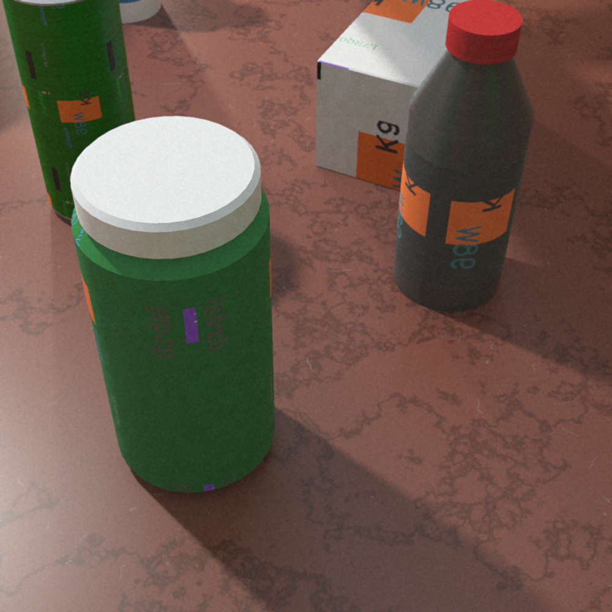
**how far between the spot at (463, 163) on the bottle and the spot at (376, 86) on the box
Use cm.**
About 11.1 cm apart.

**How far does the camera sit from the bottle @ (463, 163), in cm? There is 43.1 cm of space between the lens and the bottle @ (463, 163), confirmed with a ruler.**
That's 43.1 cm.

